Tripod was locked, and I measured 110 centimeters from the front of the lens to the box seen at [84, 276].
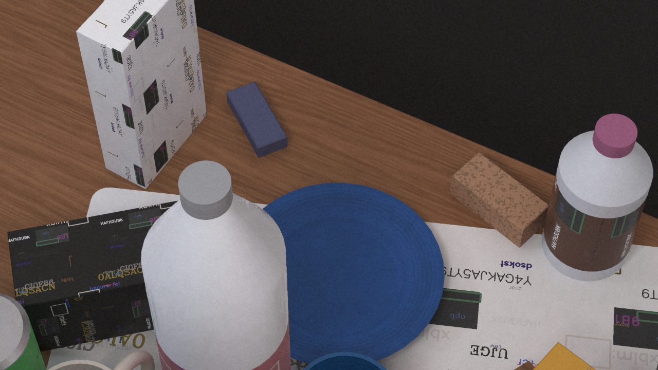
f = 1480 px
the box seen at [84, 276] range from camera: 110 centimeters.
